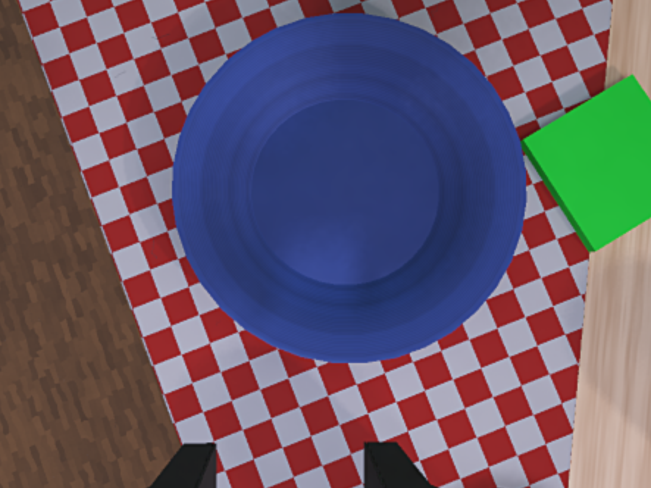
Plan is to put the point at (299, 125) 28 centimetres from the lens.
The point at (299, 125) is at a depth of 24.2 centimetres.
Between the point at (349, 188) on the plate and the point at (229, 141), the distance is 6.7 centimetres.
